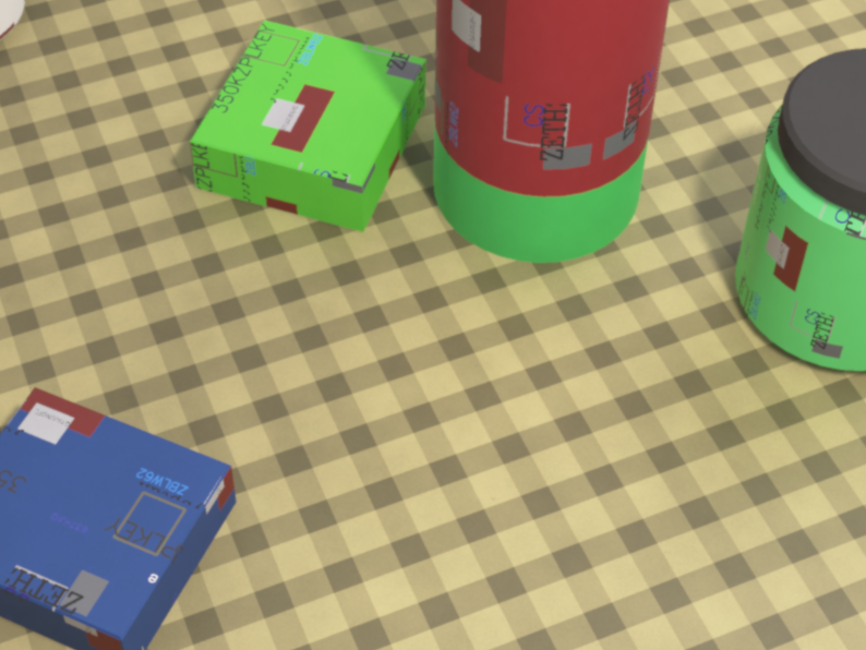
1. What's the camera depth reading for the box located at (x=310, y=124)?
69.6cm.
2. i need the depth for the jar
58.4cm.
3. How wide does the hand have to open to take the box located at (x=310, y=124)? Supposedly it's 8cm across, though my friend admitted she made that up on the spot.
8.2cm.
